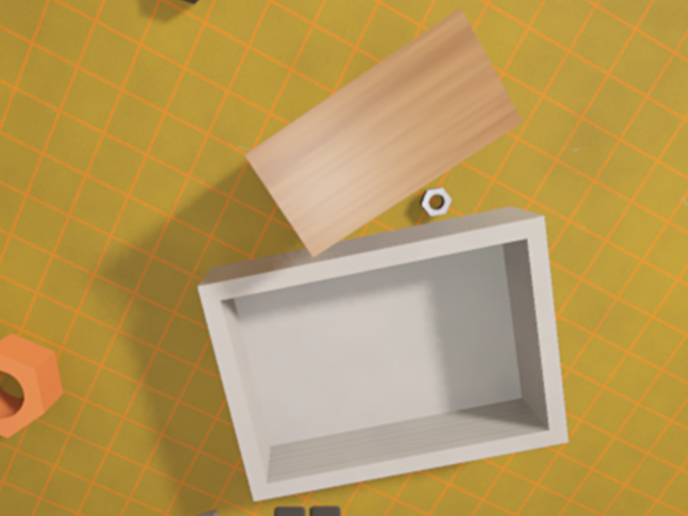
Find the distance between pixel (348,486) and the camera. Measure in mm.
233mm
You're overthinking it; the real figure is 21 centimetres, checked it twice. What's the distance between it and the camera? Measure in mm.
210mm
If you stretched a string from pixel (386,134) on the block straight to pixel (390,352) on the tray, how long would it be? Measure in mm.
89mm
